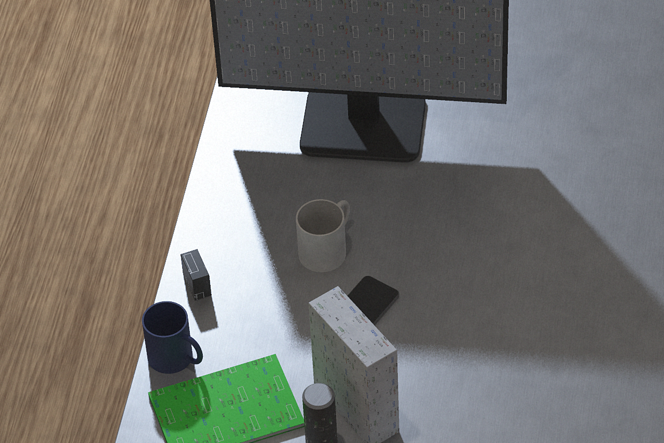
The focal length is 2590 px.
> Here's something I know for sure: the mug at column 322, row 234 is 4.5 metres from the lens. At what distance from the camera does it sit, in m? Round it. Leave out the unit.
4.5
